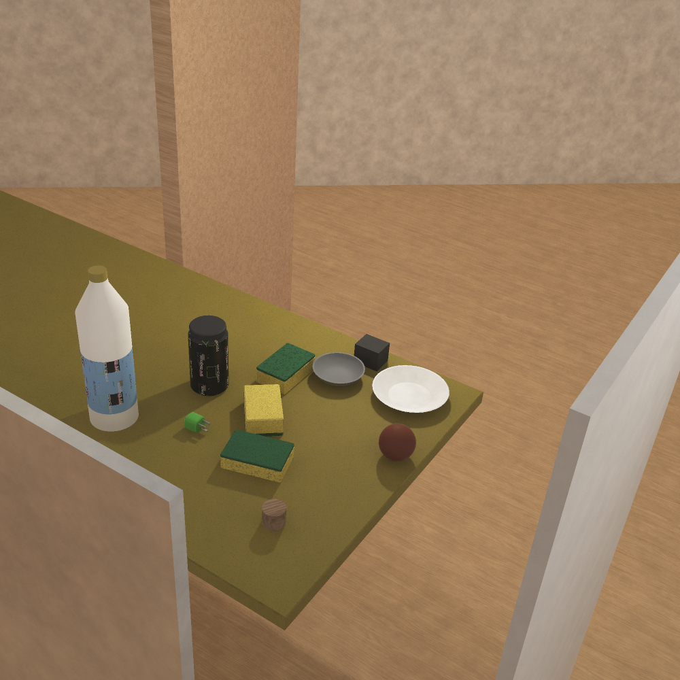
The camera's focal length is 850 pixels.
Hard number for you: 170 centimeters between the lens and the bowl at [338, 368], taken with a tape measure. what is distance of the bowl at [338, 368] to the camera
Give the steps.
Depth ≈ 170.0 cm (as stated)
Answer: 170.0 cm
